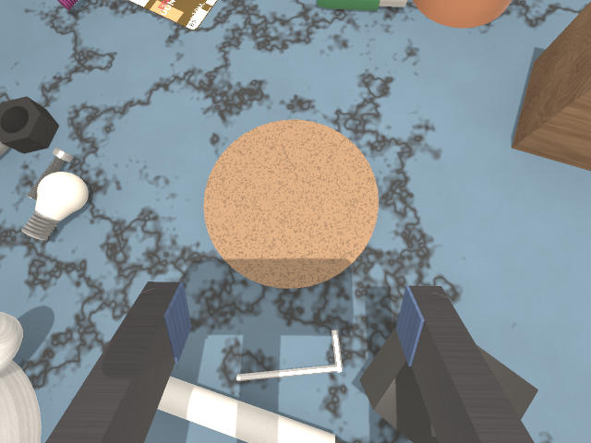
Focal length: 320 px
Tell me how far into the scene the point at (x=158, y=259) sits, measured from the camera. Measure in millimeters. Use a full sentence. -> Seen from the camera, the point at (x=158, y=259) lies at a depth of 169mm.
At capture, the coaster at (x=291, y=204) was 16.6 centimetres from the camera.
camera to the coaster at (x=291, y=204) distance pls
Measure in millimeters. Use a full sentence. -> The z-distance from the camera to the coaster at (x=291, y=204) is 166mm.
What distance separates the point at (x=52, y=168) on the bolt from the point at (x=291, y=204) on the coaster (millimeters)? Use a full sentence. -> Taking depth into account, the point at (x=52, y=168) on the bolt and the point at (x=291, y=204) on the coaster are 134mm apart.
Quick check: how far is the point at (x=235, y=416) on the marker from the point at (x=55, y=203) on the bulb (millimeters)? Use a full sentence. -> The segment joining the point at (x=235, y=416) on the marker and the point at (x=55, y=203) on the bulb has a length of 133mm.
